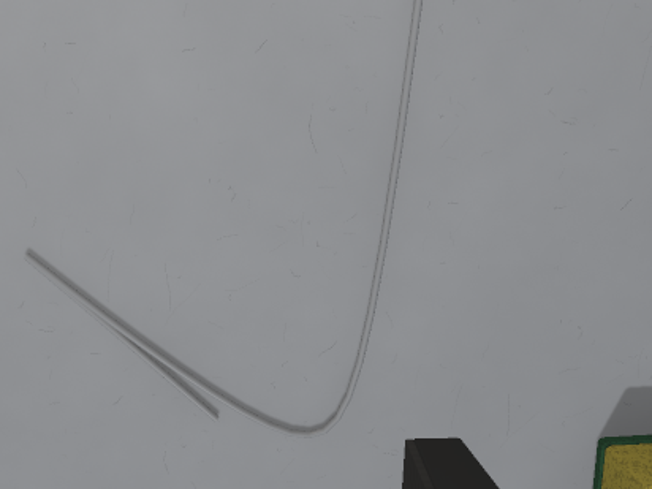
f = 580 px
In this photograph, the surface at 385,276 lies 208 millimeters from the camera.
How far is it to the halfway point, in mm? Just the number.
104
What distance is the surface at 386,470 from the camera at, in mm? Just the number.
233
